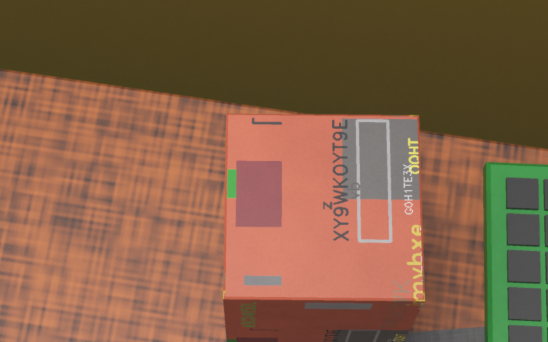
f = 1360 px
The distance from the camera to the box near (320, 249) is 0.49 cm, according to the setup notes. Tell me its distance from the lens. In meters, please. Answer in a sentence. About 0.486 meters, going by the photo. Is 0.49 cm a typo?
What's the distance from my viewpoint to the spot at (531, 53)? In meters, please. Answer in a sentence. I'd estimate 1.078 meters.
